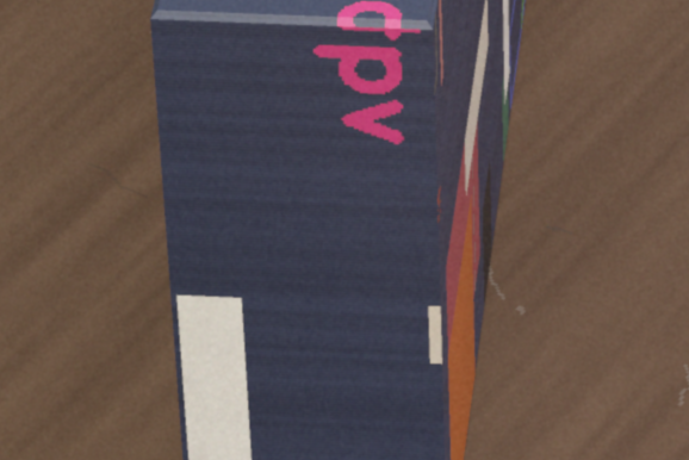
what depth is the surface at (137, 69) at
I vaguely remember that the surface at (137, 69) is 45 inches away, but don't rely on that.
28.3 inches.
